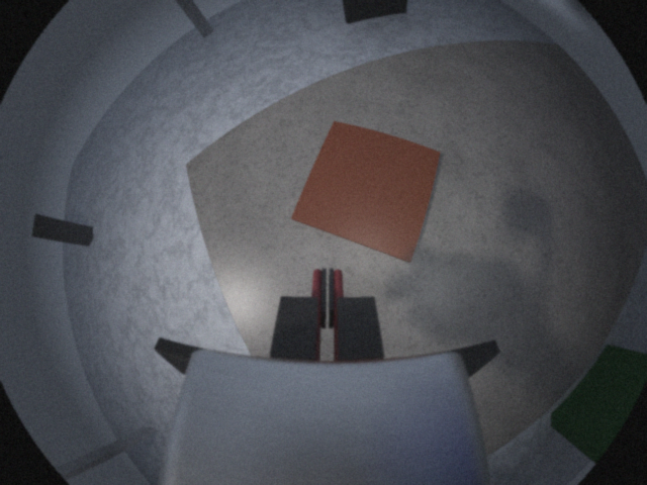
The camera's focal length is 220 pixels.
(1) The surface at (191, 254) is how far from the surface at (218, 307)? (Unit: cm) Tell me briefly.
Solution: About 38.1 cm apart.
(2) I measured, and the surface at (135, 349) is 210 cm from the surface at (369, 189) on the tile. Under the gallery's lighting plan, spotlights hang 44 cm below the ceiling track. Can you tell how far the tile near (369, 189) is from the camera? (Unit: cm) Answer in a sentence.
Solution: The camera is 17.1 cm from the tile near (369, 189).
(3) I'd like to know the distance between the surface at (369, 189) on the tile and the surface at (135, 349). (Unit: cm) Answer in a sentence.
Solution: The stated value is 210 cm.
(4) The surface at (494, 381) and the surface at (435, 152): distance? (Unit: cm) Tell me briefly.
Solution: 22.4 cm
